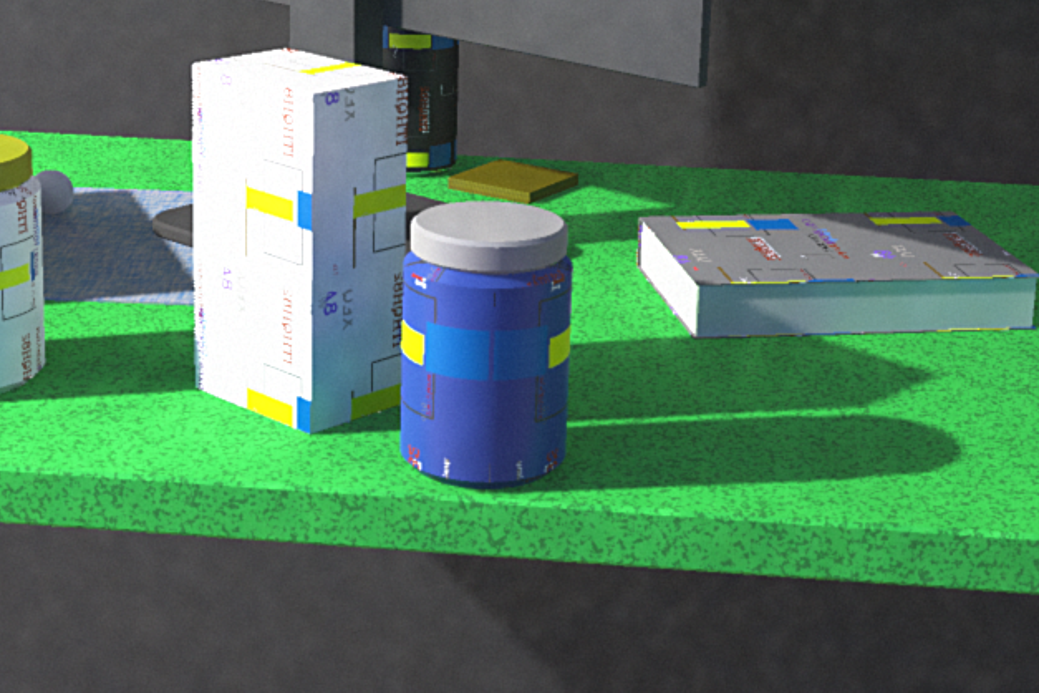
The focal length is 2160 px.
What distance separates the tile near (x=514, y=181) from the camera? The depth is 148.2cm.
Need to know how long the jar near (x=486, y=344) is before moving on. 13.2cm end to end.
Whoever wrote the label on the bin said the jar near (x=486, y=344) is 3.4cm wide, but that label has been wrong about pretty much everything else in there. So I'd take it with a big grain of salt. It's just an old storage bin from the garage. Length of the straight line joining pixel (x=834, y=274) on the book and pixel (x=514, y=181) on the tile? Close to 32.8cm.
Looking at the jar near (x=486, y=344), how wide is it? Probably around 7.5cm.
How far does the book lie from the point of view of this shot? Close to 121.1cm.
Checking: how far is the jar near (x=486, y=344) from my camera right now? It's about 95.7cm away.
